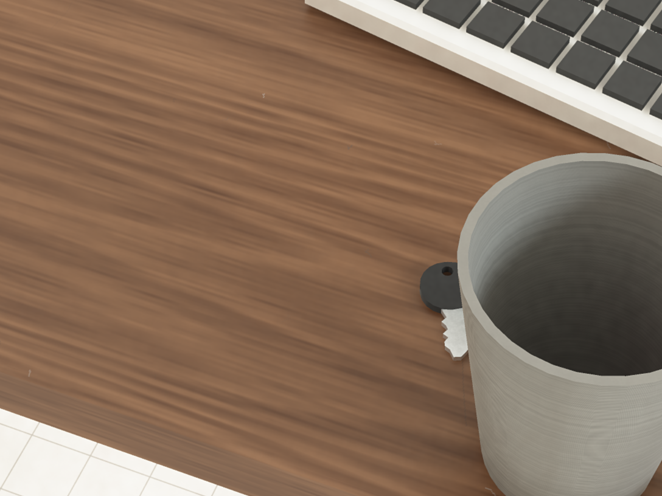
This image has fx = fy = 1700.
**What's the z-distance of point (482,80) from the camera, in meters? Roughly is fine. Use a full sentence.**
Point (482,80) sits 0.63m from the camera.

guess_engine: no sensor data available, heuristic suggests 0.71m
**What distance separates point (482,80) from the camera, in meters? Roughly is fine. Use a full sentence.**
The camera depth at point (482,80) is 0.63m.

